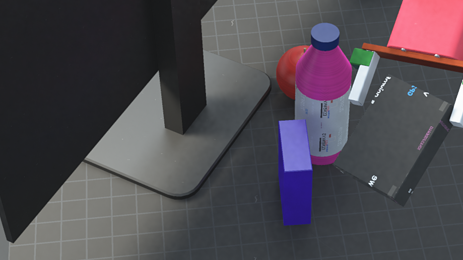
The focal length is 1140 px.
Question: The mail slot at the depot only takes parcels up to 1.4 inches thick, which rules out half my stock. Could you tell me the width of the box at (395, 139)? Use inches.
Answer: About 2.9 inches

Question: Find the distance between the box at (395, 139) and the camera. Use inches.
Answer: About 39.7 inches

